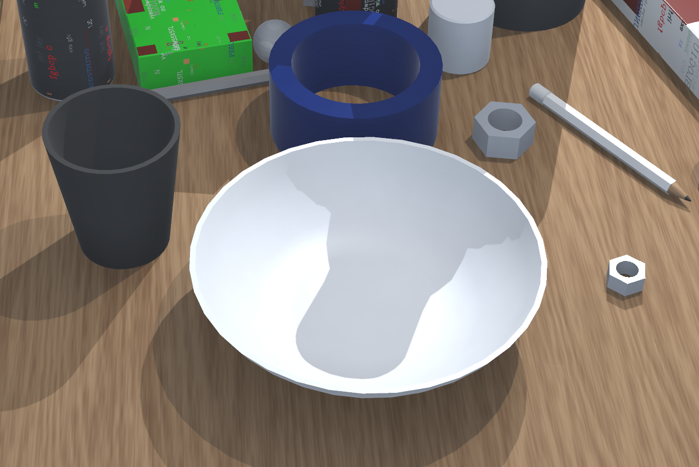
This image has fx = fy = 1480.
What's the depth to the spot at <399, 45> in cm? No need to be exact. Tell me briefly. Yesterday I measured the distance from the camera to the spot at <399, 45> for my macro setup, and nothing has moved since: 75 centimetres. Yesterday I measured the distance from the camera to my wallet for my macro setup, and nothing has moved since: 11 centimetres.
That's given as 75 centimetres.
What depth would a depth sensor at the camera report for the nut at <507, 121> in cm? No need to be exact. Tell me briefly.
75 centimetres from the camera.
